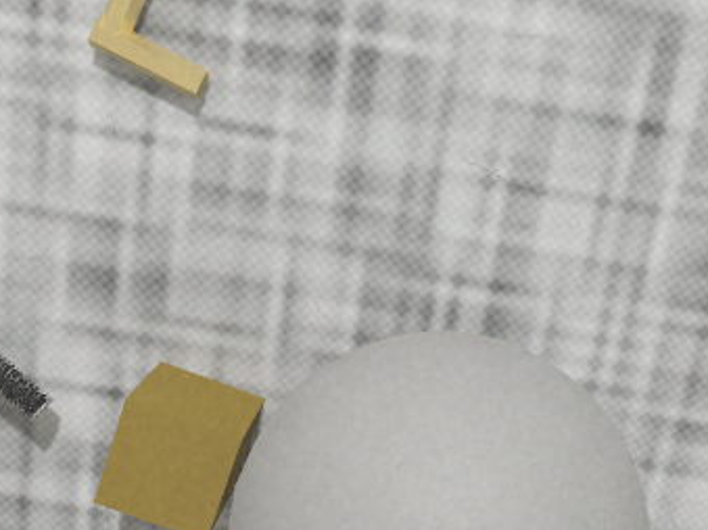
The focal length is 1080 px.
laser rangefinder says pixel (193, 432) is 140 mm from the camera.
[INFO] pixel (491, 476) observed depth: 107 mm
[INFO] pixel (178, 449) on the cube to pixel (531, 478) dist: 52 mm
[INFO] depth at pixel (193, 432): 140 mm
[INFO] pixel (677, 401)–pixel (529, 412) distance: 44 mm
